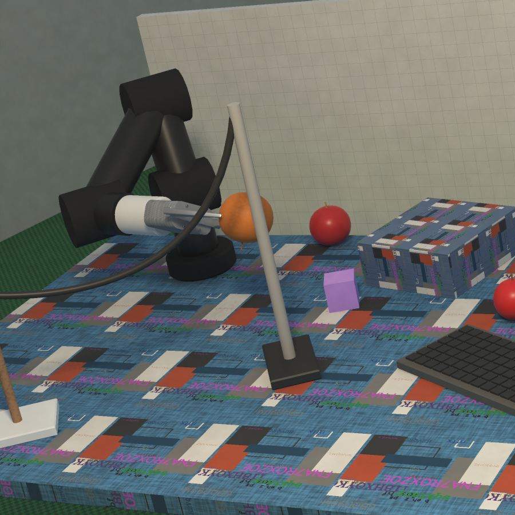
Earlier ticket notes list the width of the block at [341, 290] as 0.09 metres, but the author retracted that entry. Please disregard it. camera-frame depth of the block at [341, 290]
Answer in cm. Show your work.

True size ~ 4.8 cm
Edge pixels: (325, 293), (357, 288)
Size in pixels = sqrt((357 - 325)**2 + (293 - 288)**2) = 32 px
Focal length ~ 1550 px
Distance from the camera = focal length * true size / size in pixels = 1550 * 4.8 / 32 = 232.5 cm
